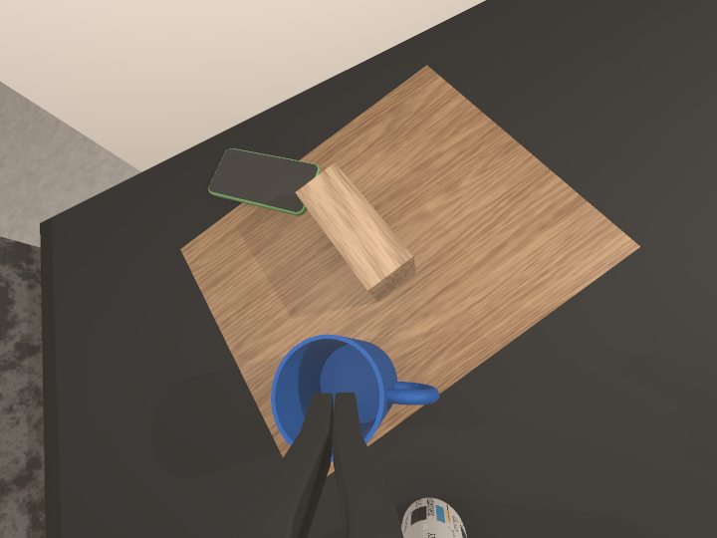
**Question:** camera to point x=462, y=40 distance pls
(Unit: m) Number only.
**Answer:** 0.387

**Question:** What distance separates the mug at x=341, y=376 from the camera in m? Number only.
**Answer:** 0.305

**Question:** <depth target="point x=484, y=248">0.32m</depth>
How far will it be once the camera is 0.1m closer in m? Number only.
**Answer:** 0.22

